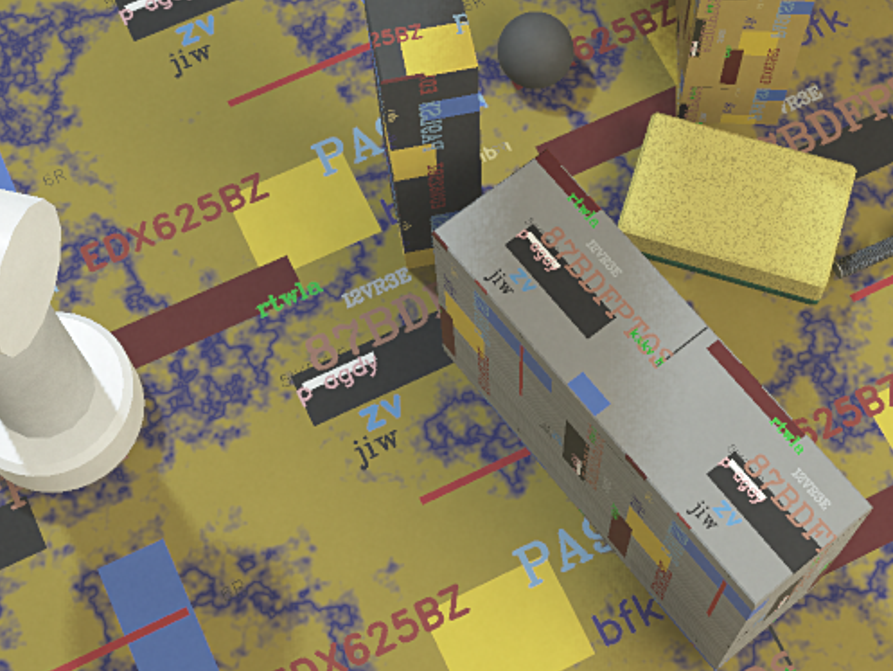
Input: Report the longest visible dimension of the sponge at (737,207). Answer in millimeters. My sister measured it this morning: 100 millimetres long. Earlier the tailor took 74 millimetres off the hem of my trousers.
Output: 100
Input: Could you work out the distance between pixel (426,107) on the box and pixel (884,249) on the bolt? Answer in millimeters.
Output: 256
